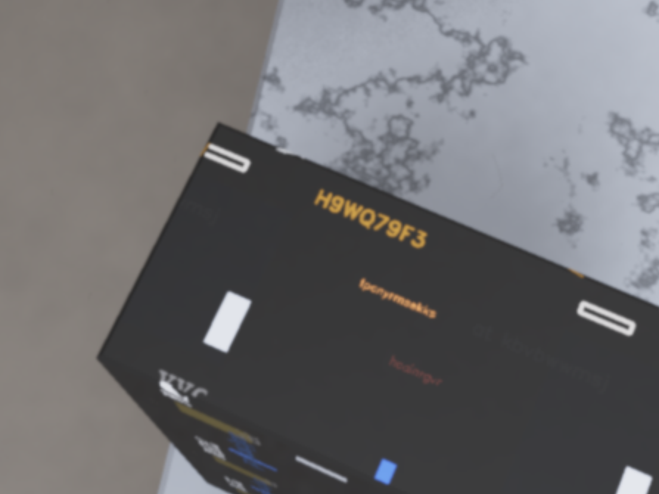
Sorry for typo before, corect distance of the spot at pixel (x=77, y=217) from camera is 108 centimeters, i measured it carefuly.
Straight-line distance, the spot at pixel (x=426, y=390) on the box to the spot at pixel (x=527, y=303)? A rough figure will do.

2 centimeters

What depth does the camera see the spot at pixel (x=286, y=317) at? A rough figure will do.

17 centimeters

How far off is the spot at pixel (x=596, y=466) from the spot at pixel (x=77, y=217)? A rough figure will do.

95 centimeters

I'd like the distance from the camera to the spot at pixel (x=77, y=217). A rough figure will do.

108 centimeters

